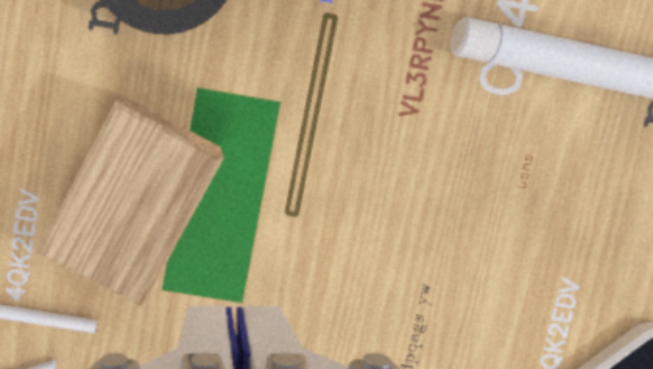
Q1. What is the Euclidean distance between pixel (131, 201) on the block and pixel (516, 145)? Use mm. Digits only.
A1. 137

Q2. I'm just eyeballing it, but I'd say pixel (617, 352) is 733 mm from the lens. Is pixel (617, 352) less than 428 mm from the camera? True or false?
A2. True.

